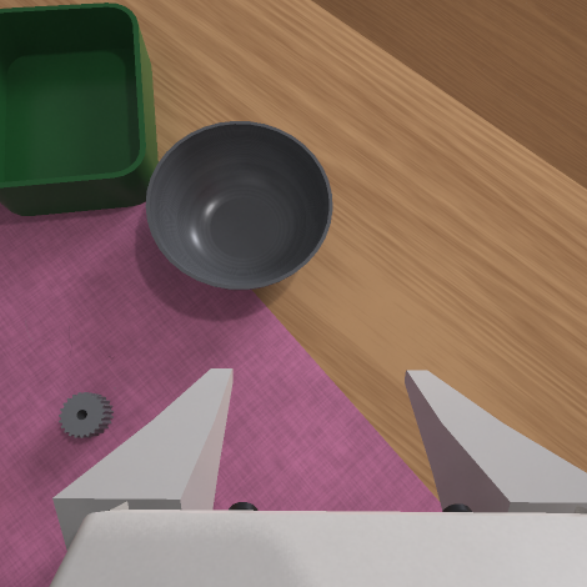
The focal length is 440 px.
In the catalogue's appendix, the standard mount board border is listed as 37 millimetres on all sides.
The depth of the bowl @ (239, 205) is 412 millimetres.
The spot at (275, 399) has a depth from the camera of 367 millimetres.
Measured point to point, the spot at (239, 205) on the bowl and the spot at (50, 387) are 224 millimetres apart.
